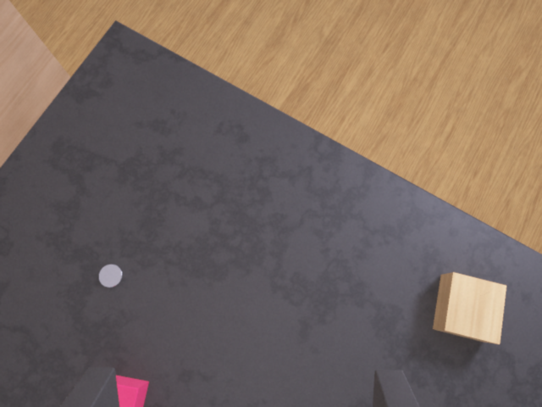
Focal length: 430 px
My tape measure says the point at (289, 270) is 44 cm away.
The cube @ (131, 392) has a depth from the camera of 37.3 cm.
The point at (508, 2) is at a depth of 181.4 cm.
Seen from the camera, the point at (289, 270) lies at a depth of 44 cm.
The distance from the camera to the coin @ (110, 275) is 43.1 cm.
